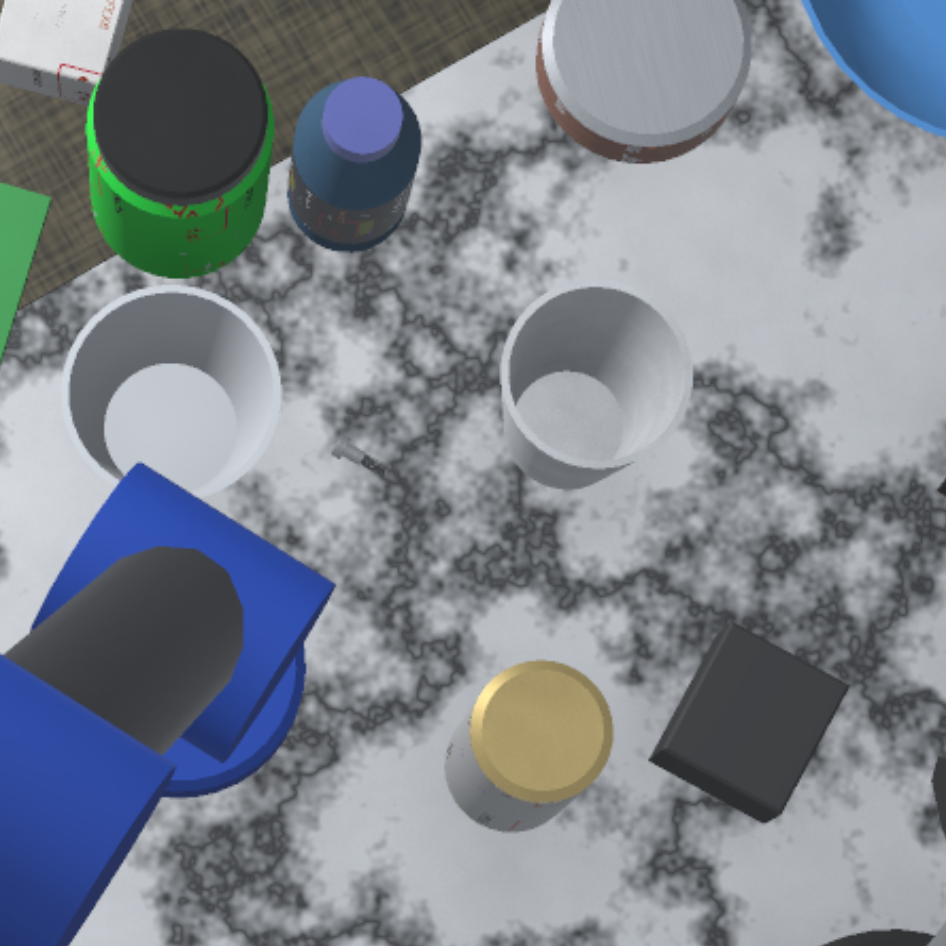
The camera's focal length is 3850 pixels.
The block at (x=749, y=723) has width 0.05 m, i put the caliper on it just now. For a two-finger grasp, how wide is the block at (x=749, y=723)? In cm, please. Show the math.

Actual size ≈ 5.0 cm (from the question)
No estimate is needed, so the answer is 5.0 cm.
